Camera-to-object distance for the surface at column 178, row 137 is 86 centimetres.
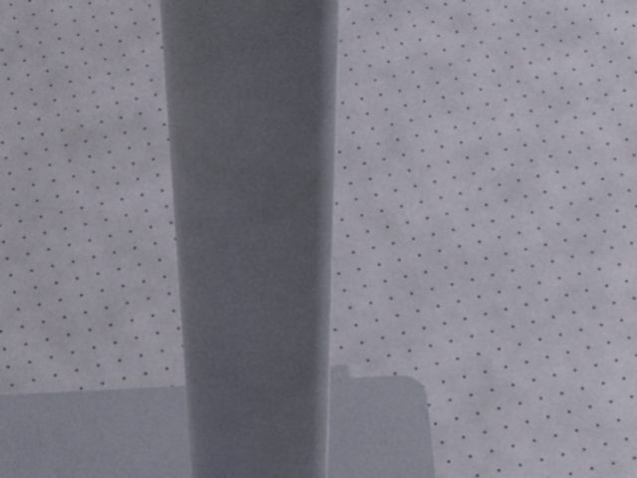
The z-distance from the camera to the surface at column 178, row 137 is 86 centimetres.
